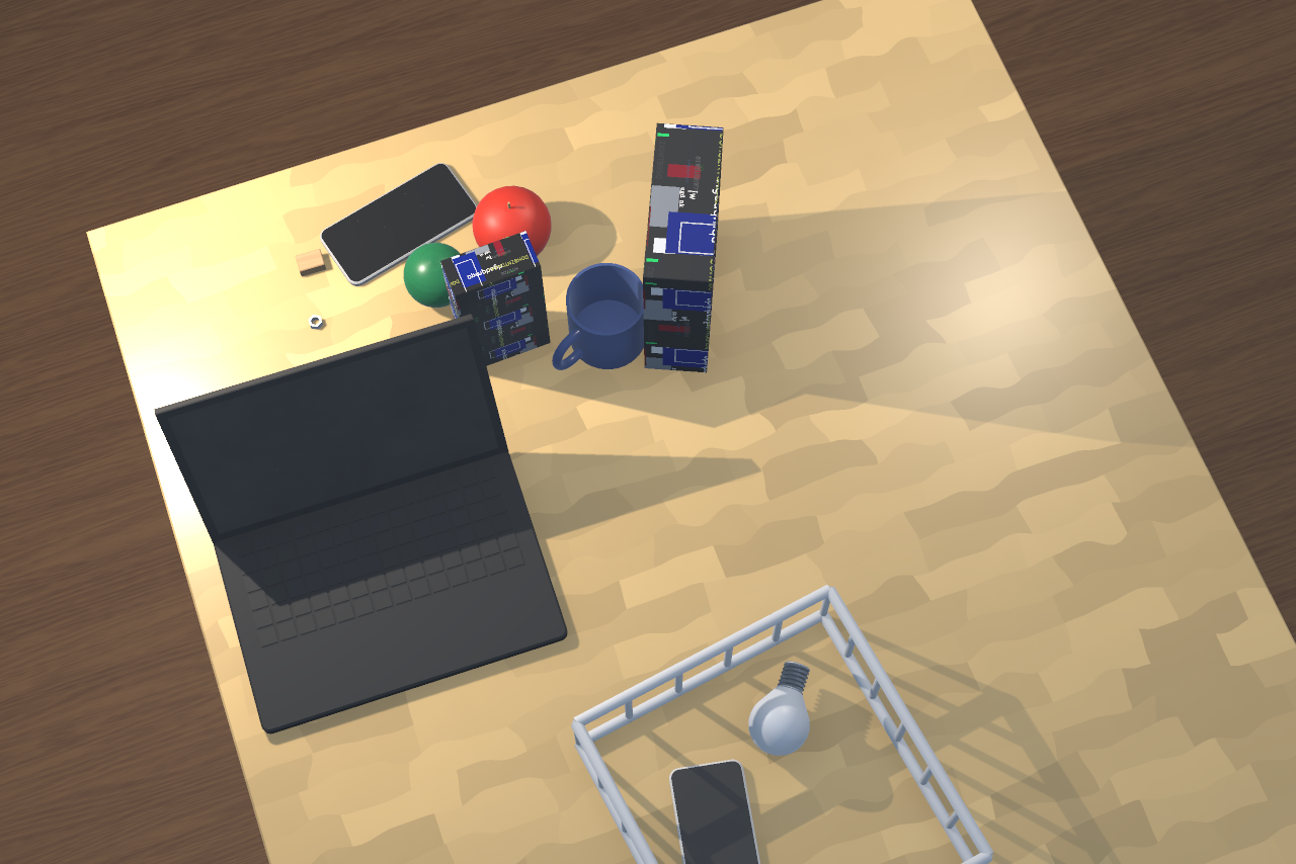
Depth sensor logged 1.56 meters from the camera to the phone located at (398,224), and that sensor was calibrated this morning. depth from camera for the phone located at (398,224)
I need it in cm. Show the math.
Depth = 156.0 cm, as given
There's nothing to calculate: the depth is 156.0 cm.
